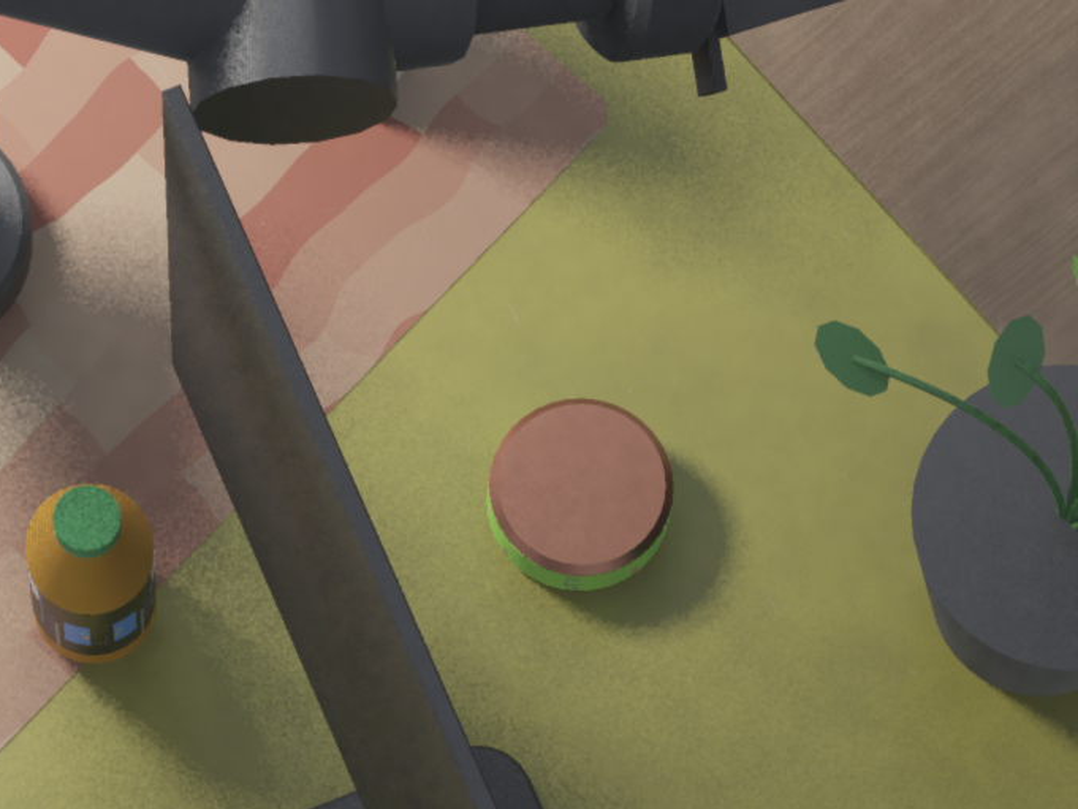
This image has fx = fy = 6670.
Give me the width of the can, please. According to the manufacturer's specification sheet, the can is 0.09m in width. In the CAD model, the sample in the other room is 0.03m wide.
0.09m
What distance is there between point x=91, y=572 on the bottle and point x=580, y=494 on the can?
0.26m
